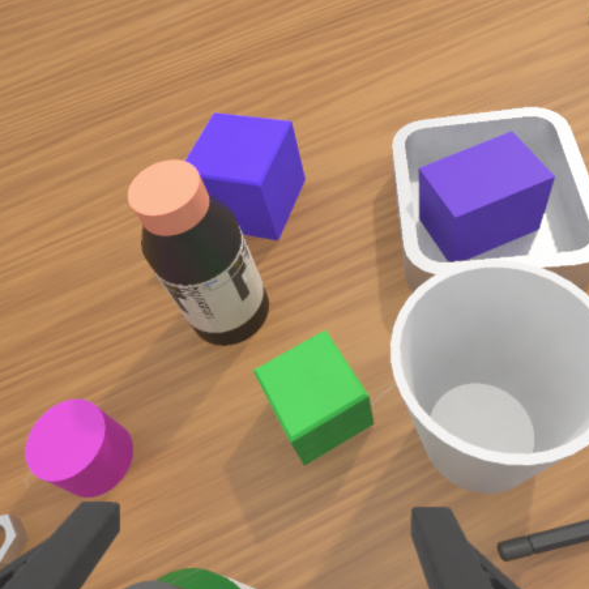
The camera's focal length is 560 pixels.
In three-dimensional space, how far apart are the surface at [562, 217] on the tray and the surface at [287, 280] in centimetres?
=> approximately 15.3 cm
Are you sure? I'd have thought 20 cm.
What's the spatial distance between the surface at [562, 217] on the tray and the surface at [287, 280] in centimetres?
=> approximately 15.3 cm
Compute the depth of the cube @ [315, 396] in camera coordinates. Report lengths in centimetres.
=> approximately 23.4 cm
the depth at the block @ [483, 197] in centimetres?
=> approximately 26.3 cm
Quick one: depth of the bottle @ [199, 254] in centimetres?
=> approximately 23.6 cm
